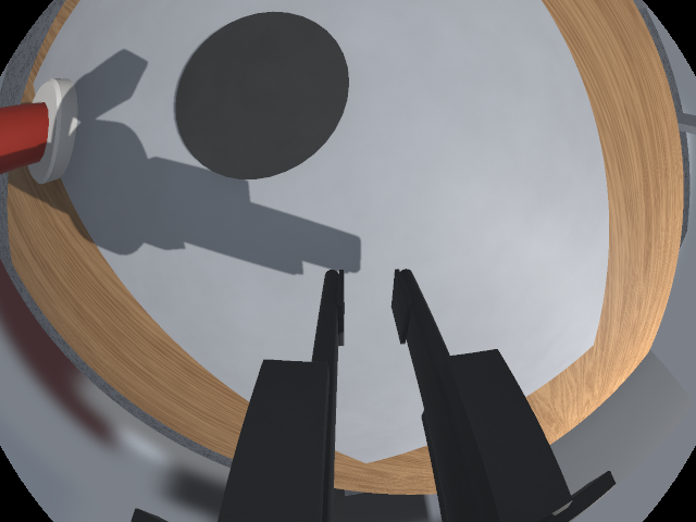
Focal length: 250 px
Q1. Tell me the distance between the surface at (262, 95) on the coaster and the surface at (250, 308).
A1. 12.4 cm.

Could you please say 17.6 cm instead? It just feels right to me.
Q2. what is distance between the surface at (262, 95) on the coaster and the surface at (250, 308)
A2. 12.4 cm.

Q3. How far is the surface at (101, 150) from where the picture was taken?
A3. 9.4 cm.

